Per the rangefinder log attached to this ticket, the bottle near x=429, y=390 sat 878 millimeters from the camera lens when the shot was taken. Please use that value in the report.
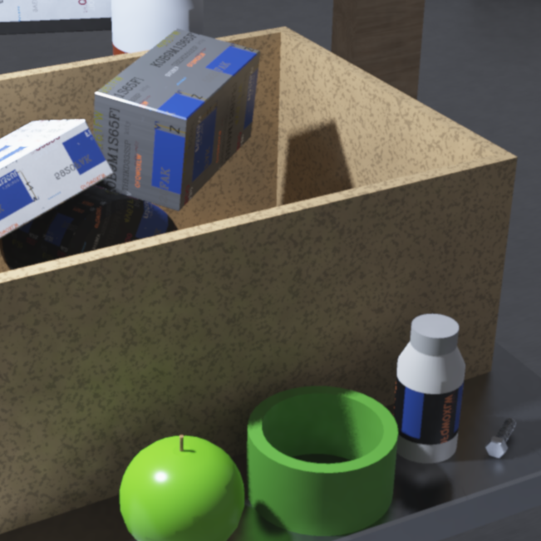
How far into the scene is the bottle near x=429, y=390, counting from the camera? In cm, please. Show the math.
Depth ≈ 87.8 cm (given)
There's nothing to calculate: the depth is 87.8 cm.
